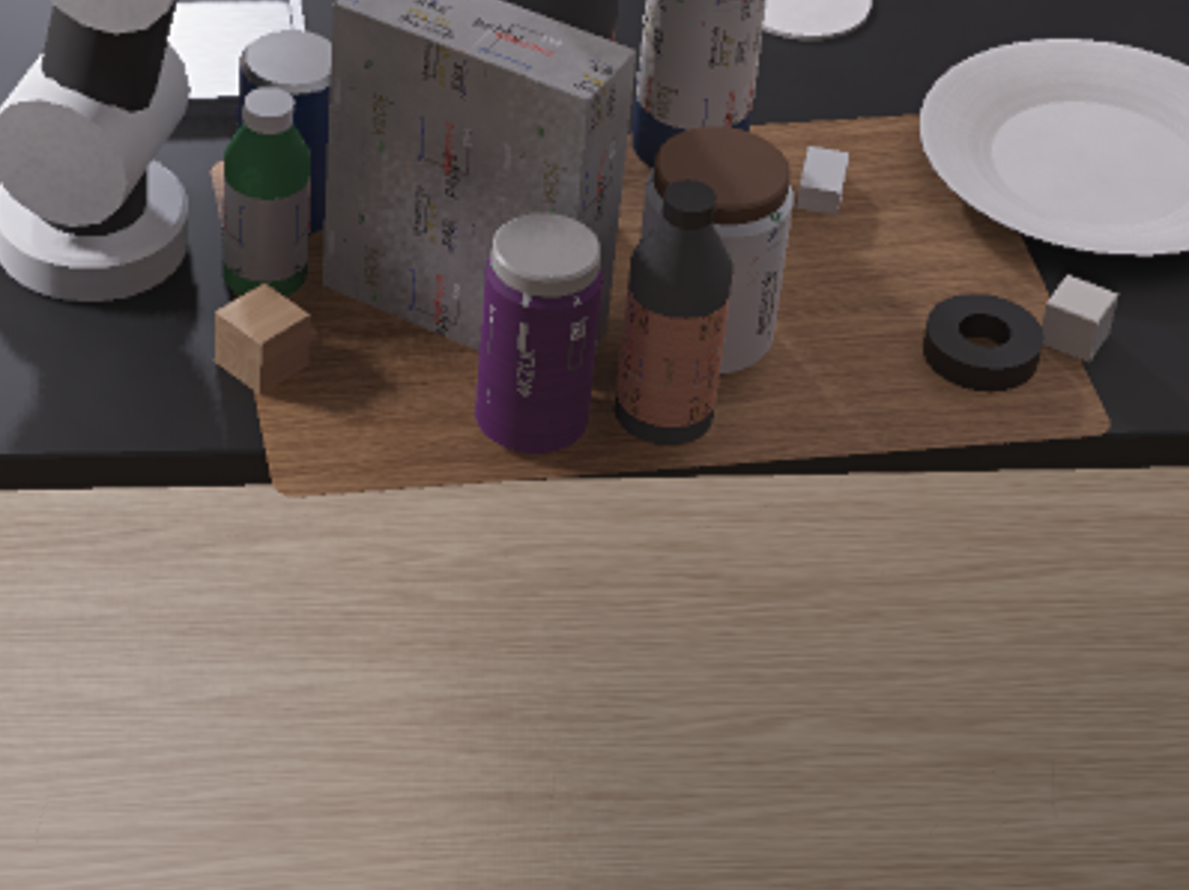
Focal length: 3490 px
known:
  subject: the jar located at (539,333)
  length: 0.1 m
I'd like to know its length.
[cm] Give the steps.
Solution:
True size ≈ 10.0 cm (as stated)
Answer: 10.0 cm
